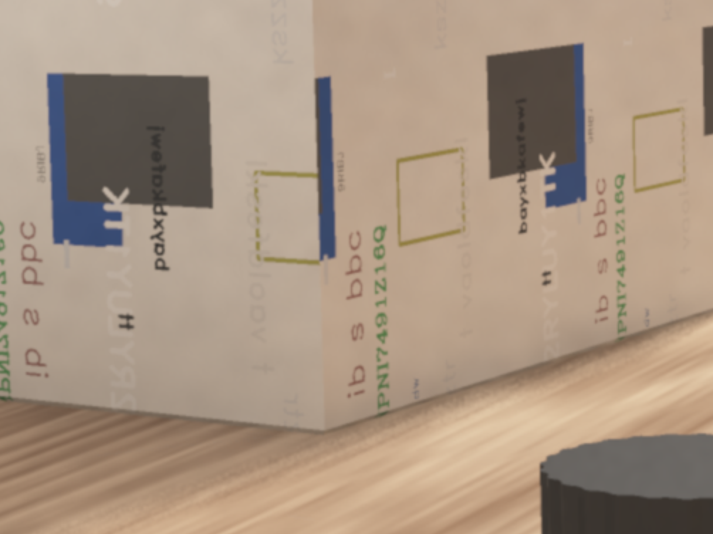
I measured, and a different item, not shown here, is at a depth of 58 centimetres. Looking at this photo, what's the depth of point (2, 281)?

Around 38.1 centimetres.

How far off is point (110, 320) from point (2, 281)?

Around 1.9 centimetres, point to point.

